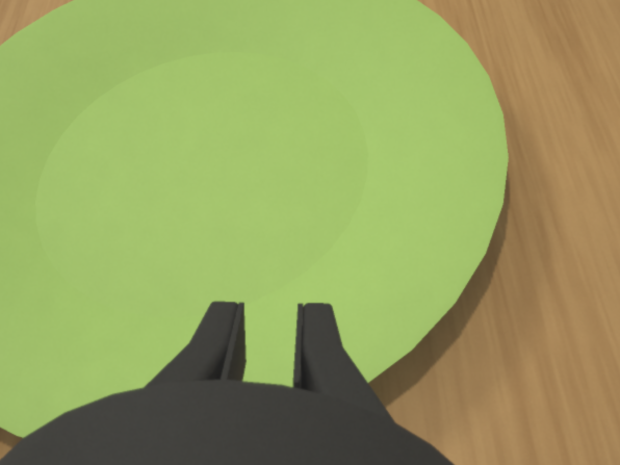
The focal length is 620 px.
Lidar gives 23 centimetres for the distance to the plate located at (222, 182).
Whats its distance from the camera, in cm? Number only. 23
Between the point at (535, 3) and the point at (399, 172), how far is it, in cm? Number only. 11
